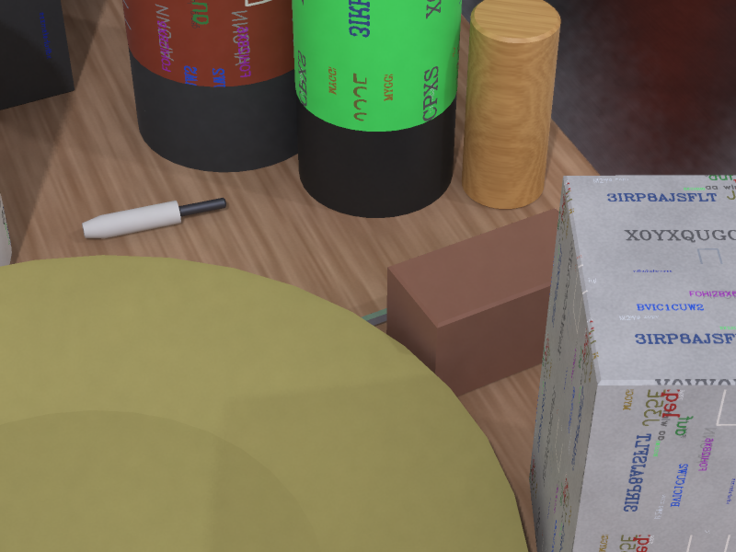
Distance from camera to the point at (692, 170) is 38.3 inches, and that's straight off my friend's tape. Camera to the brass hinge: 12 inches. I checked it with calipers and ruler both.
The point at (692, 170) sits 38.3 inches from the camera.
